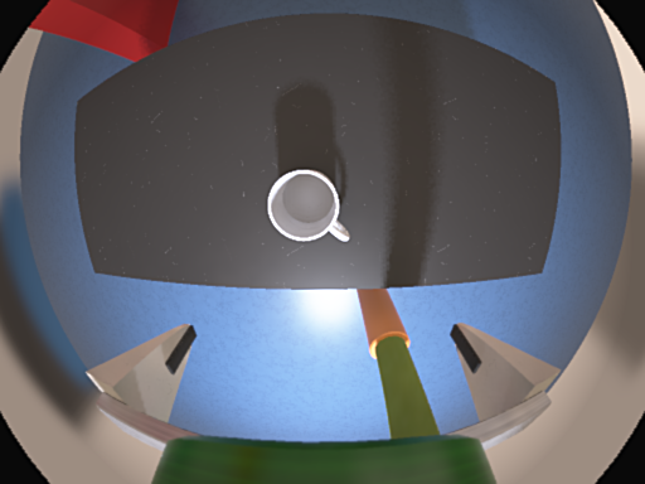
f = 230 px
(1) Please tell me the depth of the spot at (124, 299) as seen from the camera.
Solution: Approximately 1406 millimeters
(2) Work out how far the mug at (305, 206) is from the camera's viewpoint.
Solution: Approximately 358 millimeters
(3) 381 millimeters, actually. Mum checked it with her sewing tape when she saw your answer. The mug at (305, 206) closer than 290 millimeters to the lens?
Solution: No
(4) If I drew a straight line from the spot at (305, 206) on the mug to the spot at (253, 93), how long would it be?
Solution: Approximately 223 millimeters
